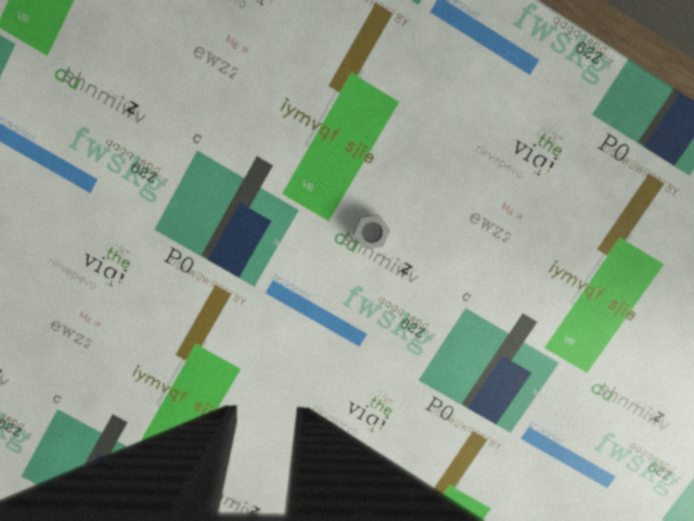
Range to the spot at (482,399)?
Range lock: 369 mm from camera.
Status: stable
369 mm
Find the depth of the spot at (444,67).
about 332 mm
